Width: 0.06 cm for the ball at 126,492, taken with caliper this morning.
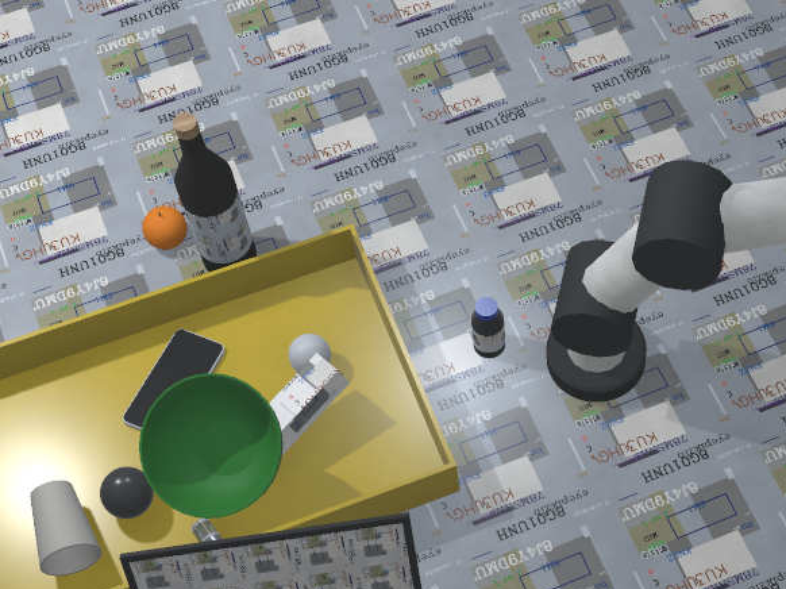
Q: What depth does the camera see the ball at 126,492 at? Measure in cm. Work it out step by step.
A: 0.06 cm can't be right, so I'll go by the picture.
Physical size ≈ 6.0 cm
Endpoints: (104, 504), (147, 481)
Apparent size = √((147 - 104)² + (504 - 481)²) = 49 px
Focal length ≈ 1560 px
Distance from the camera = focal length × physical size / apparent size = 1560 × 6.0 / 49 = 191.0 cm
